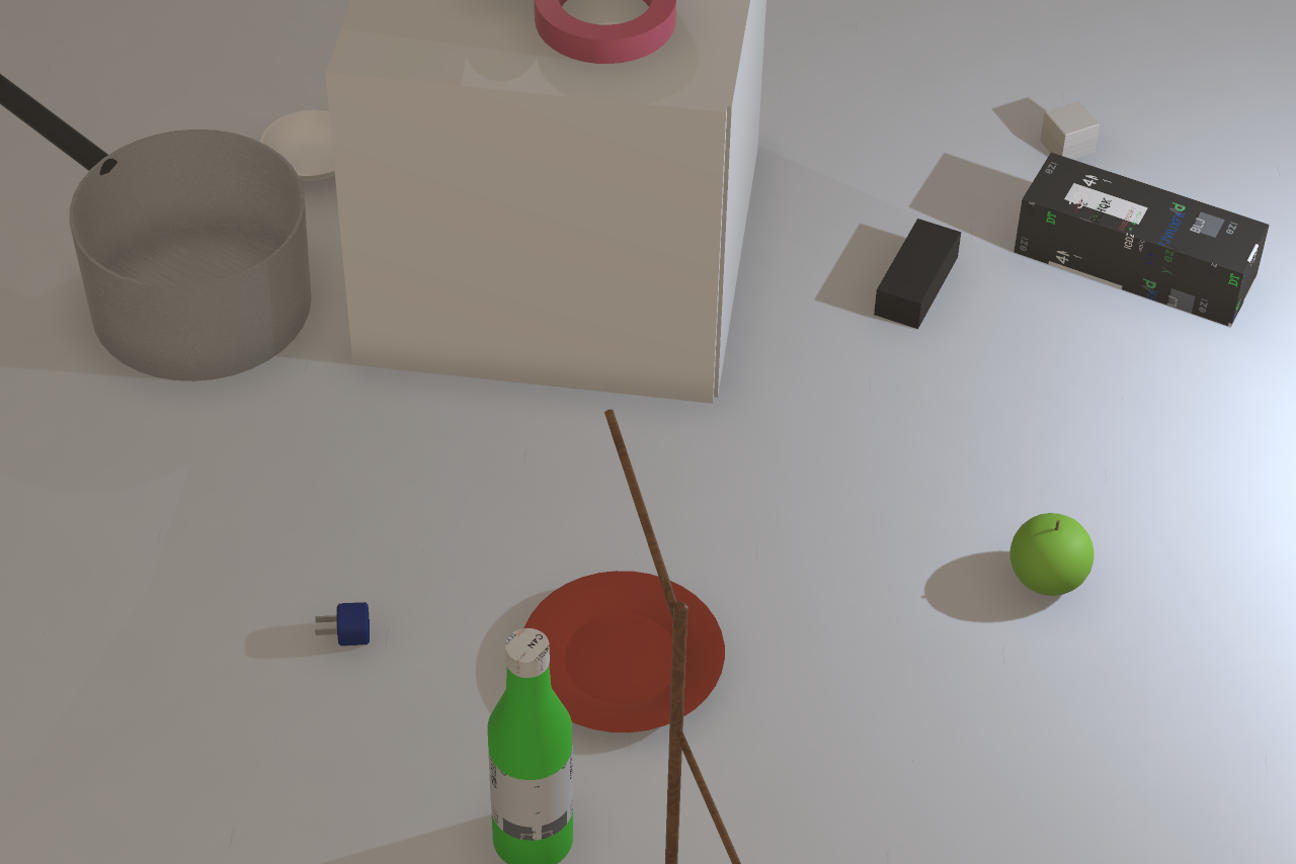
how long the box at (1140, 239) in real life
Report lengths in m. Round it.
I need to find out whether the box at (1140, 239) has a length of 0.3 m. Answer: I'd say 0.2 m.
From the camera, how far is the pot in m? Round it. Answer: The pot sits about 2.5 m away.
